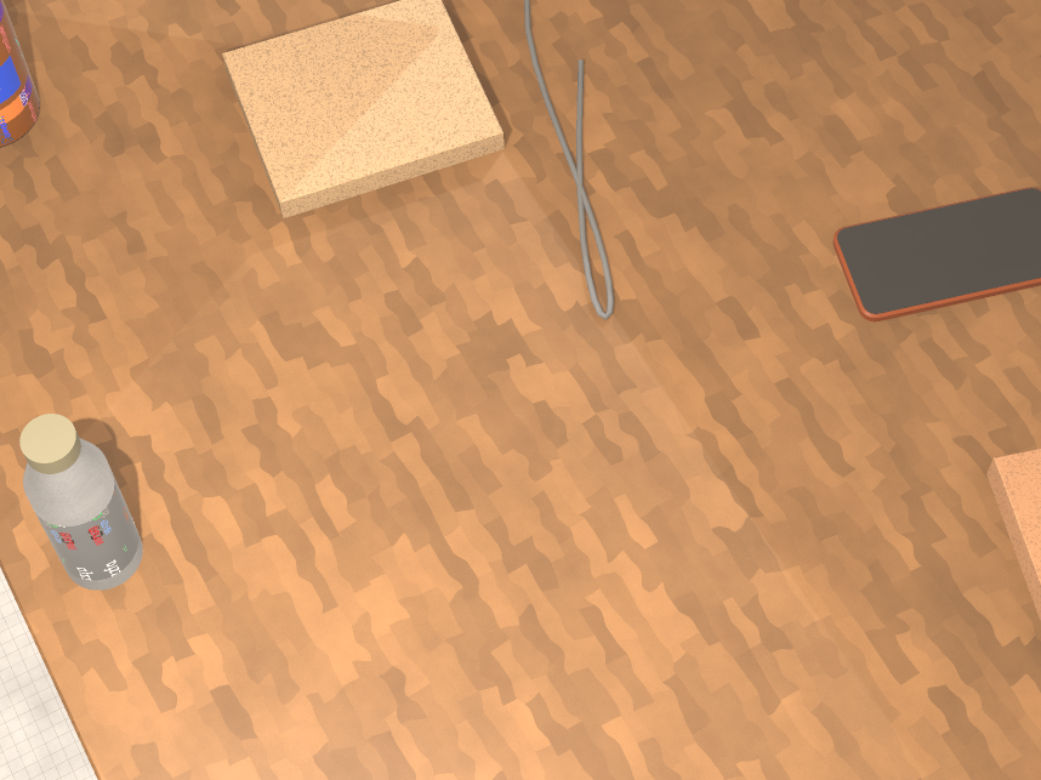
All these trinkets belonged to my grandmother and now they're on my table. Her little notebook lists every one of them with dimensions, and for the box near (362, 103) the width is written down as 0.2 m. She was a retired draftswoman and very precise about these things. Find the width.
0.2 m
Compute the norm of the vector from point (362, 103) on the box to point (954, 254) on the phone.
I get 0.52 m.
